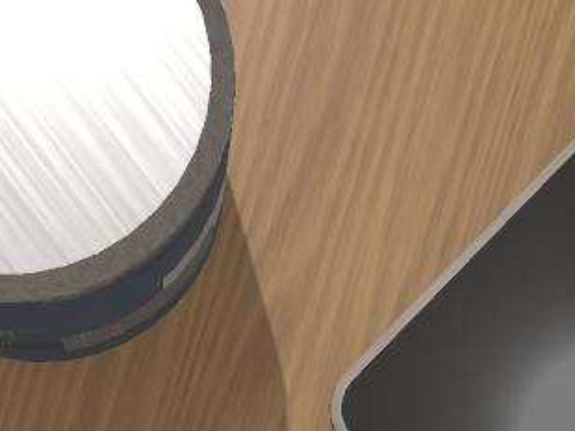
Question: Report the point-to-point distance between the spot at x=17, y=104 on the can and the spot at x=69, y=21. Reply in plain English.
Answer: 1.6 cm

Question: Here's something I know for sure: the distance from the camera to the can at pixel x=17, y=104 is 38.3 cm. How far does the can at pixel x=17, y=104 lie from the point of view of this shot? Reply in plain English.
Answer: The camera is 38.3 cm from the can at pixel x=17, y=104.

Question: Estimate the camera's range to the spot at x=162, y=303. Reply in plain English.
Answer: The camera is 46.2 cm from the spot at x=162, y=303.

